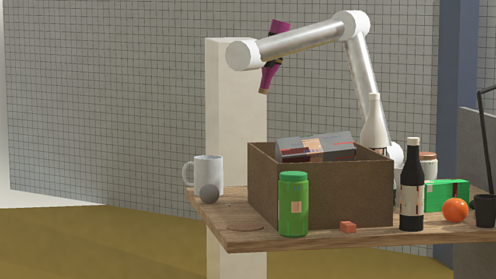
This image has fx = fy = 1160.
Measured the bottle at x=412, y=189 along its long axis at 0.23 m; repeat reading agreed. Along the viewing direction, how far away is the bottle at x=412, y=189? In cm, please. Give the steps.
Actual size ≈ 23.0 cm (as stated)
Endpoints: (411, 231), (413, 137)
Size in pixels = √((413 - 411)² + (231 - 137)²) = 94 px
Distance from the camera = focal length × actual size / size in pixels = 1160 × 23.0 / 94 = 283.8 cm
